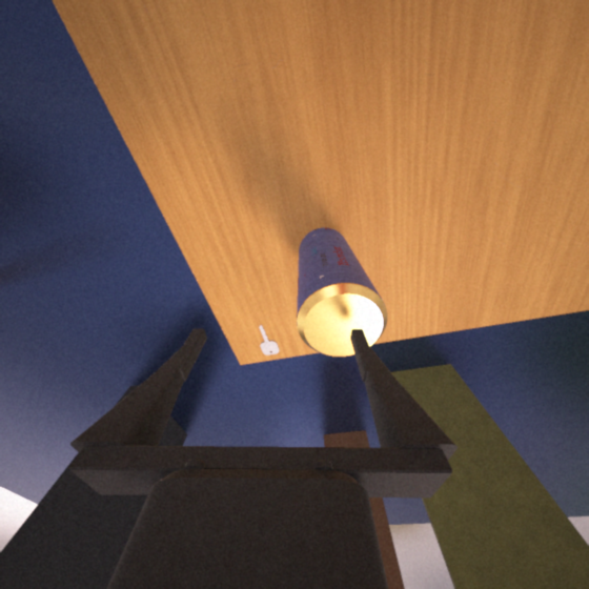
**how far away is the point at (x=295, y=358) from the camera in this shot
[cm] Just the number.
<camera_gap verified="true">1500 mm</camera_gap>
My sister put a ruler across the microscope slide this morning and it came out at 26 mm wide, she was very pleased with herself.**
150

